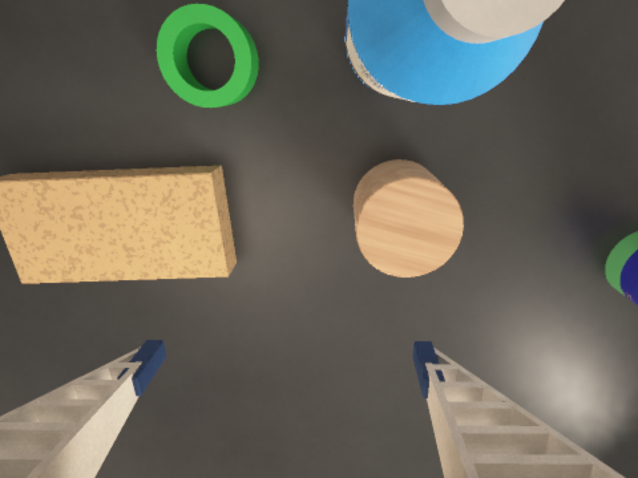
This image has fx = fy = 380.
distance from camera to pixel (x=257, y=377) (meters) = 0.303
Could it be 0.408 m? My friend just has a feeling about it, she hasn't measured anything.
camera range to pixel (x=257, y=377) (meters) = 0.303
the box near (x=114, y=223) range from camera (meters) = 0.235
